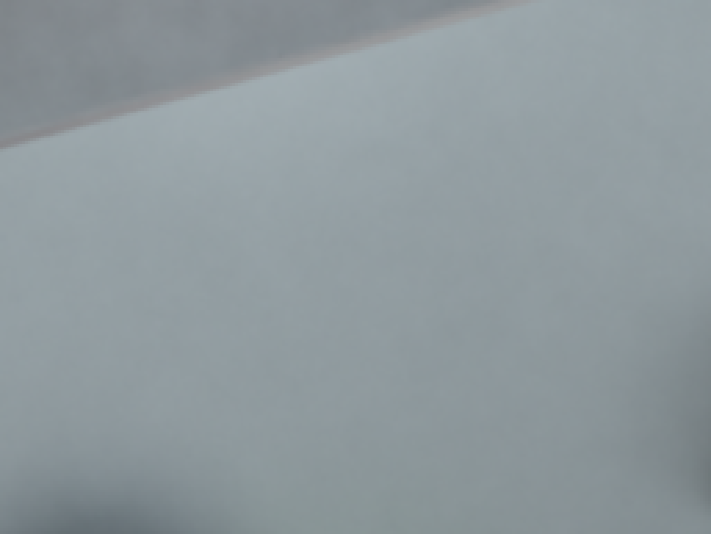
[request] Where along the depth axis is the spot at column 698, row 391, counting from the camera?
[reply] 29.9 centimeters.
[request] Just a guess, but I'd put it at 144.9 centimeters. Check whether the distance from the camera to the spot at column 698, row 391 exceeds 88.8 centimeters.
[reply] Nope.
